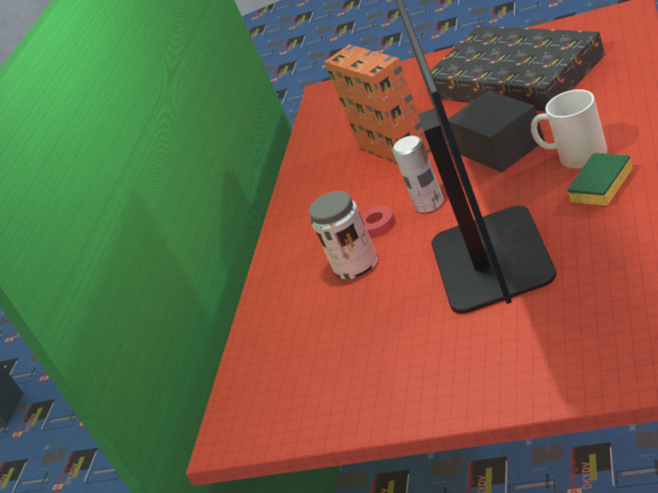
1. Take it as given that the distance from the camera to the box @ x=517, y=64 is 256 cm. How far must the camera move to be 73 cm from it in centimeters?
183 cm
